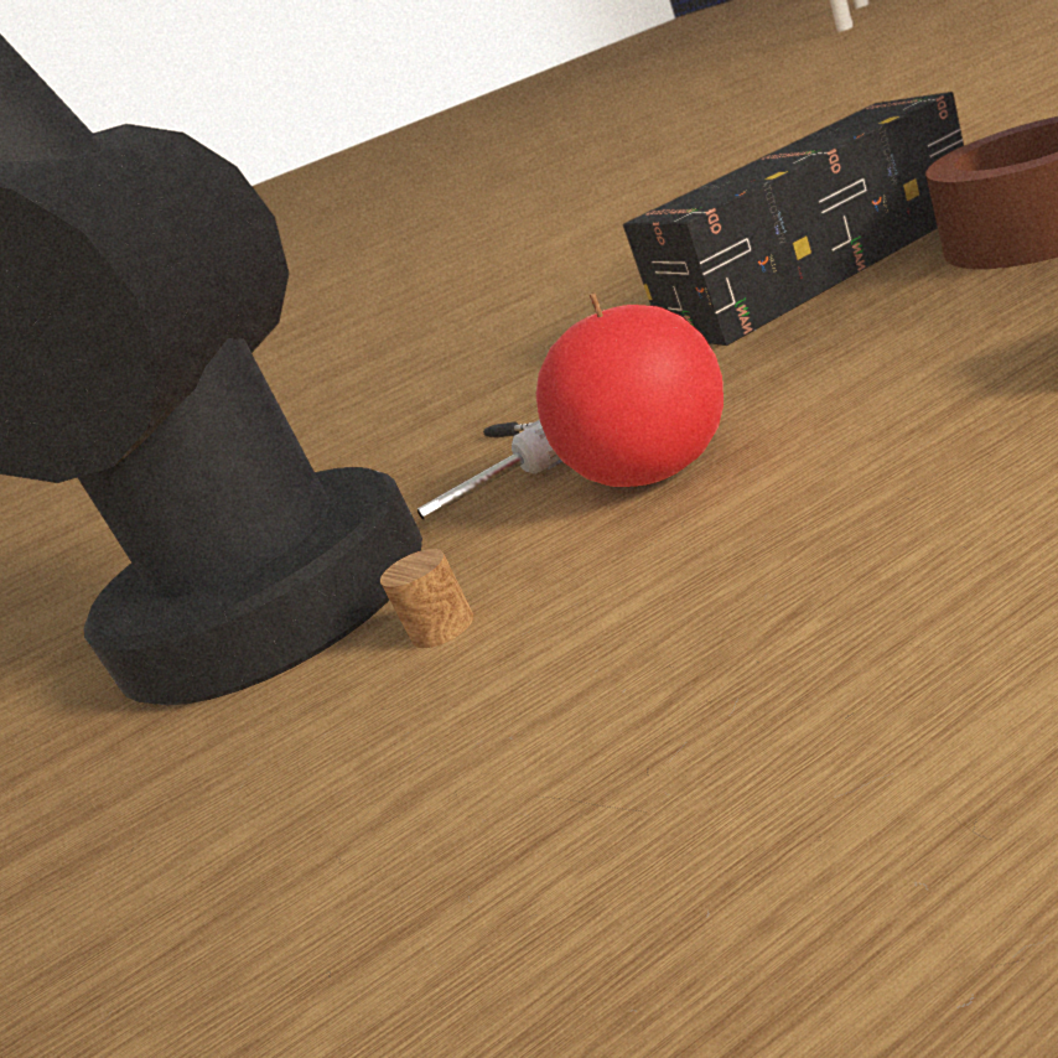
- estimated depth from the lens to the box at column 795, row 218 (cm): 61.8
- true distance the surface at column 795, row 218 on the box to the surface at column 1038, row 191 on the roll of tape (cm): 13.4
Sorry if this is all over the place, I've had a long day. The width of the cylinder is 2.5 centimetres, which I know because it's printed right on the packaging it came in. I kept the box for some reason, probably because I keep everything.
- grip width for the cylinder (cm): 2.5
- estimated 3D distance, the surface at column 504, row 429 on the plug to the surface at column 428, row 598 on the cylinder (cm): 20.7
